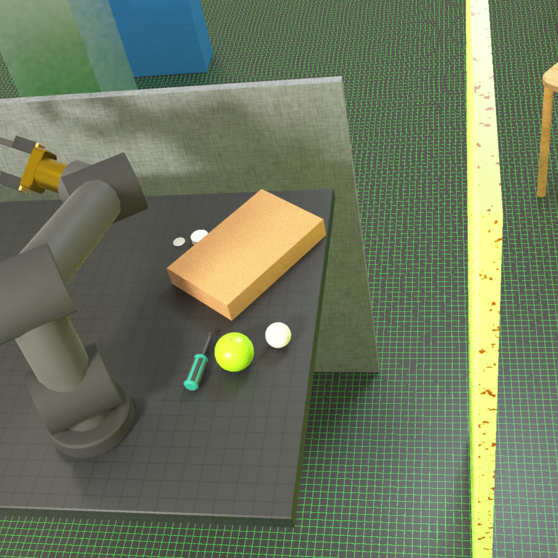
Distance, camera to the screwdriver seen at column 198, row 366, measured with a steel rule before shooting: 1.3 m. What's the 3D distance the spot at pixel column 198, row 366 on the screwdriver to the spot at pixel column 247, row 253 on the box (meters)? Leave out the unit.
0.23
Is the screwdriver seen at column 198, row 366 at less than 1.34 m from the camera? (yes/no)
Yes.
